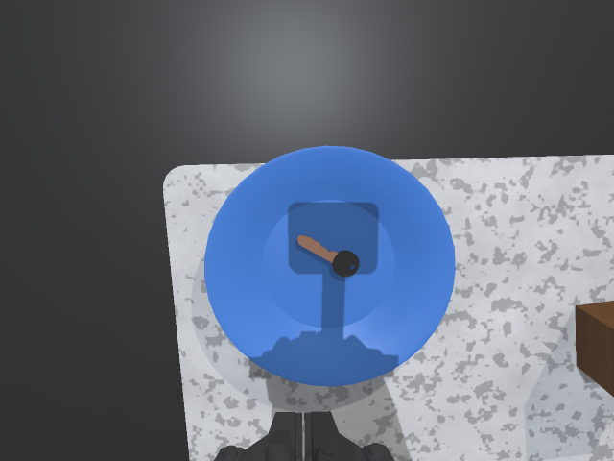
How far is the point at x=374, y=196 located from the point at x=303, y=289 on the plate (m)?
About 0.086 meters apart.
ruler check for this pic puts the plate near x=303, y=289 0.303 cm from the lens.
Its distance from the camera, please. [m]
0.303 cm can't be right. It looks like about 0.303 meters.
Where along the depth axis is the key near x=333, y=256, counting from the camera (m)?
0.295 meters from the camera.
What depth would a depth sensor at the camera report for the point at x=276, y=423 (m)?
About 0.143 meters from the camera.
